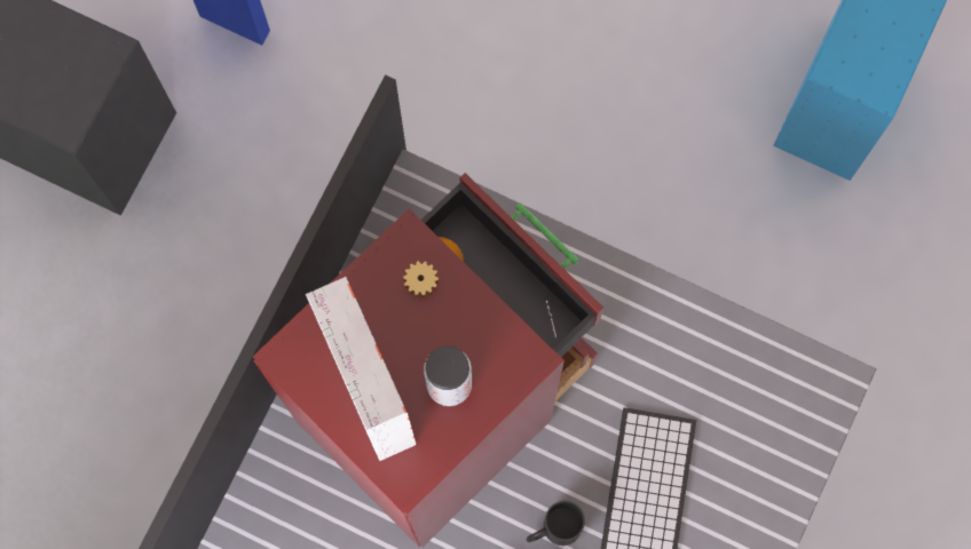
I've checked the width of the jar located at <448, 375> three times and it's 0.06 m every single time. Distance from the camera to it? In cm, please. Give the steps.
Real size ≈ 6.0 cm (your figure)
Edge pixels: (426, 380), (470, 371)
Size in pixels = √((470 − 426)² + (380 − 371)²) = 45 px
Focal length ≈ 1870 px
Distance from the camera = focal length × real size ÷ size in pixels = 1870 × 6.0 ÷ 45 = 249.3 cm
